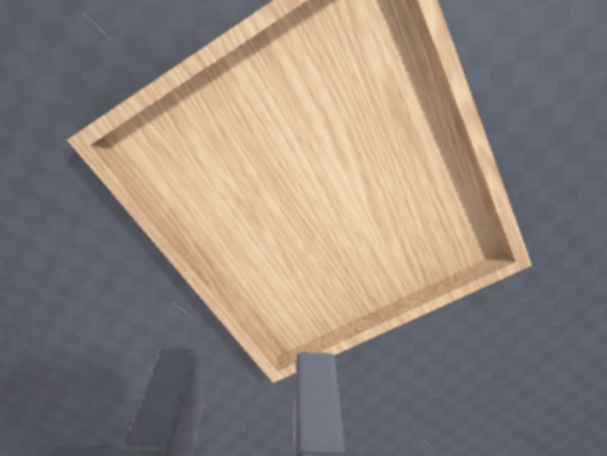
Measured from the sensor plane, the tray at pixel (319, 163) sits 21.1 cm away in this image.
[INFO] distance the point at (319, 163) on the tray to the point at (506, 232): 11.1 cm
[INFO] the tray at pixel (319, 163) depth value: 21.1 cm
